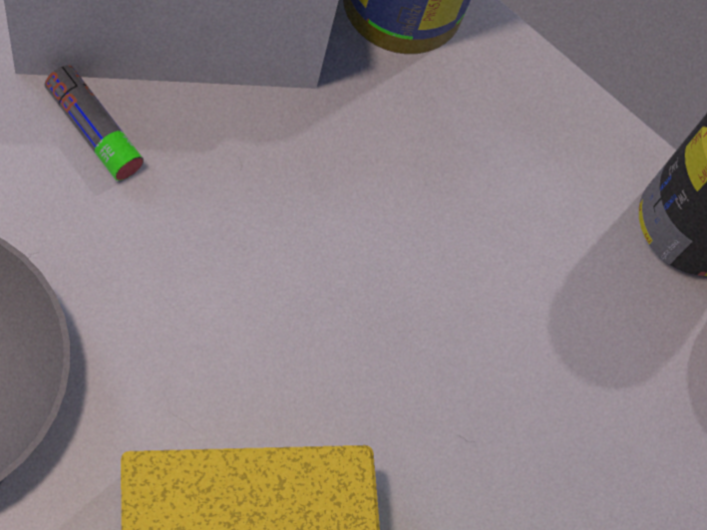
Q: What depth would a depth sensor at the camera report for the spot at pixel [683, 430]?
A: 64.9cm
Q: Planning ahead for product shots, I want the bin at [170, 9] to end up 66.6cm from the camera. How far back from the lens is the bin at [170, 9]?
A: 62.2cm
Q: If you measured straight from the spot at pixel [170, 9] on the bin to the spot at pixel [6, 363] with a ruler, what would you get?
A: 18.9cm
